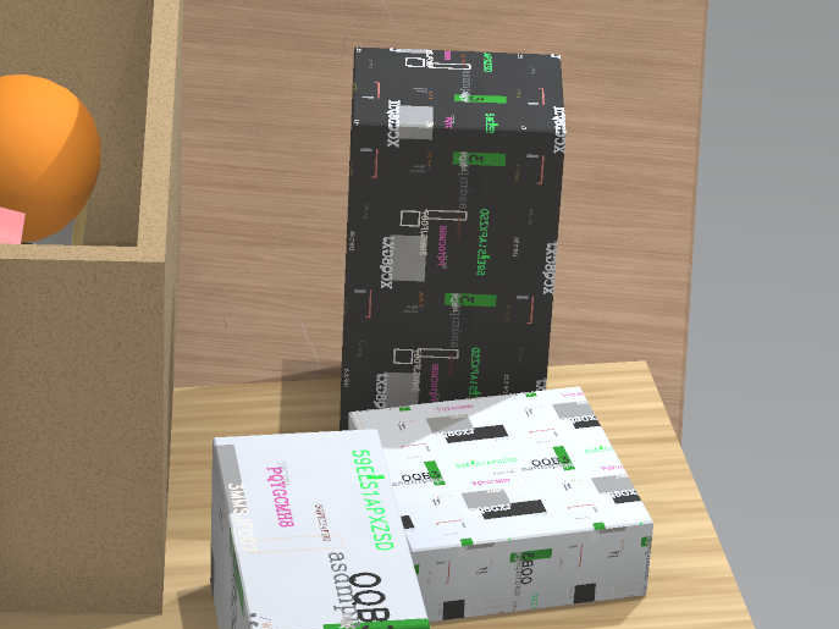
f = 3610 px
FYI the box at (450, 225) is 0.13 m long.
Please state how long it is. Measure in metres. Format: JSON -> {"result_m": 0.13}
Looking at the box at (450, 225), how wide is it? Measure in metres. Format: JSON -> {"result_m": 0.08}
